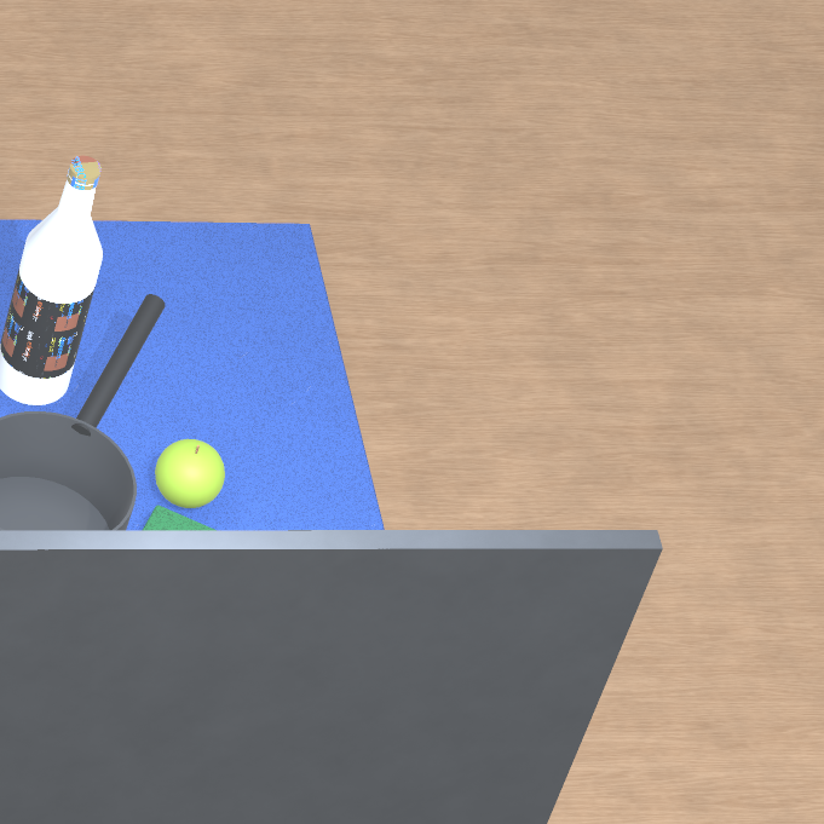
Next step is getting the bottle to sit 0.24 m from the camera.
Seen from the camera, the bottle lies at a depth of 4.65 m.
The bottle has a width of 0.07 m.
